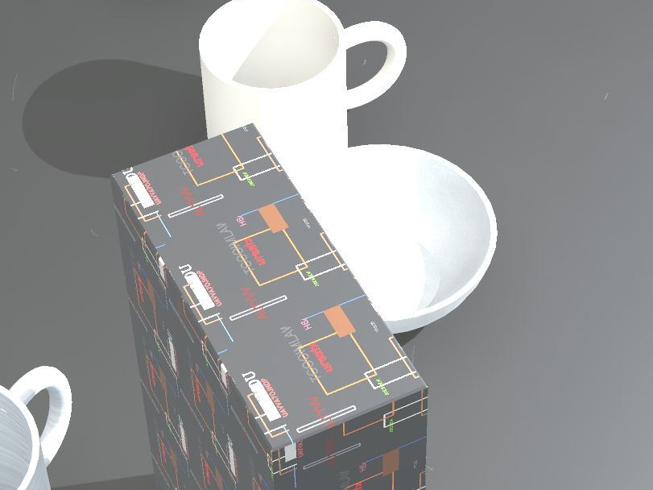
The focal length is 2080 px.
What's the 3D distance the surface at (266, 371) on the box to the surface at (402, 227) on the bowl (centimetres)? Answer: approx 34.1 cm
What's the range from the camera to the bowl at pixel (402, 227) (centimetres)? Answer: Depth: 105.6 cm.
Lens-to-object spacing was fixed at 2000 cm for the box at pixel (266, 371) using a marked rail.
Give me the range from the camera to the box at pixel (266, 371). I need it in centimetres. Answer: I think there's been a mix-up: it looks like 72.5 cm, not 2000 cm.
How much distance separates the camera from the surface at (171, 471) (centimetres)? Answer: Looks like 89.4 cm.
